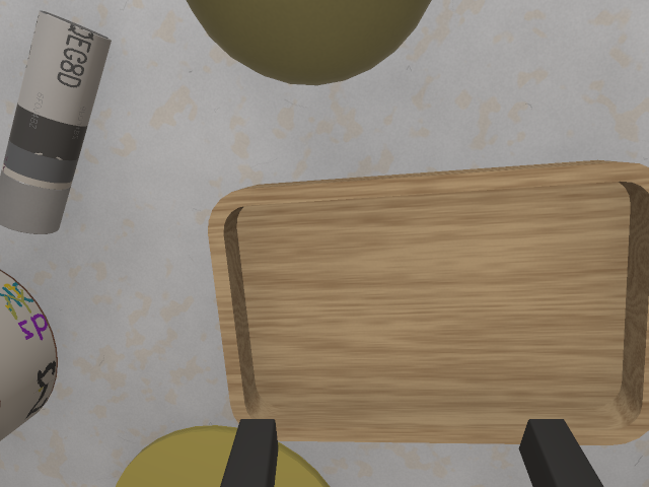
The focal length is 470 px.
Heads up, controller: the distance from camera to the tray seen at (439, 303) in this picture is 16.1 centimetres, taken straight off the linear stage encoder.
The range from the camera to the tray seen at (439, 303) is 16.1 centimetres.
